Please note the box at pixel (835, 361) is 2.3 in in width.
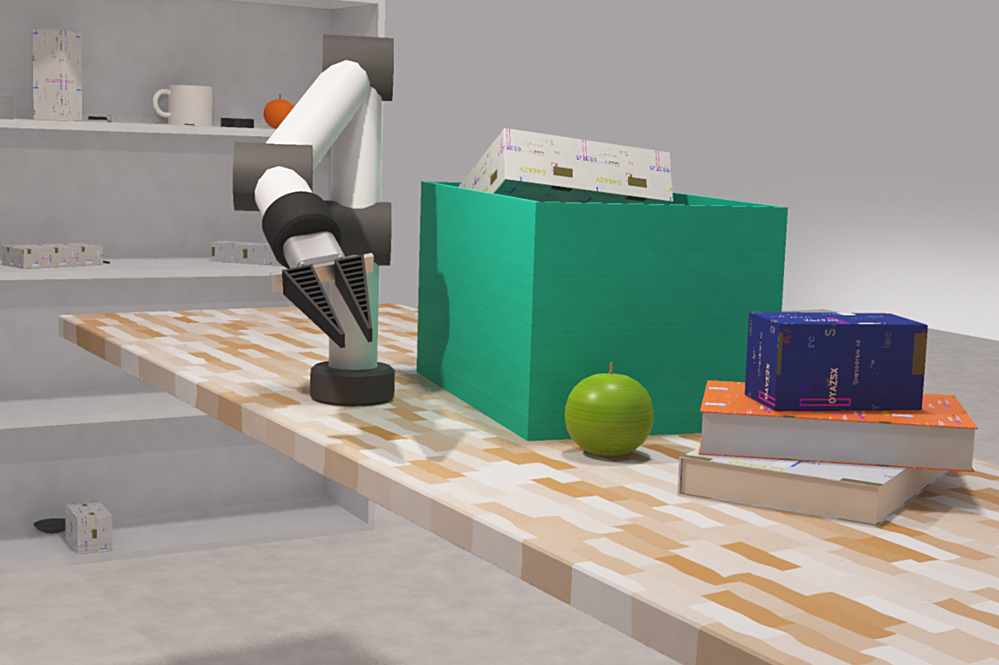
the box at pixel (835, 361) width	2.3 in.
